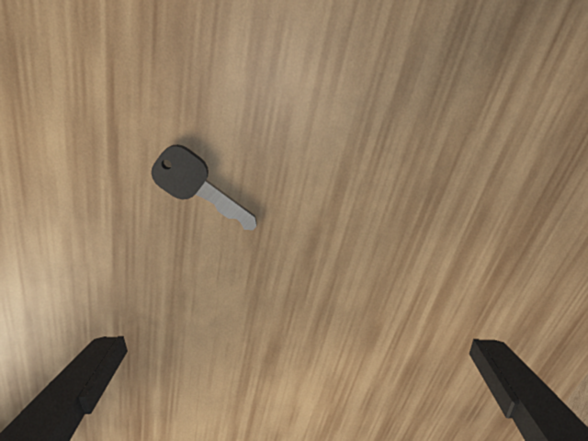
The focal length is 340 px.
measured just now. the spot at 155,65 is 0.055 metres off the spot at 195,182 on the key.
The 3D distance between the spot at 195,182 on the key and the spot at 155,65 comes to 0.055 metres.
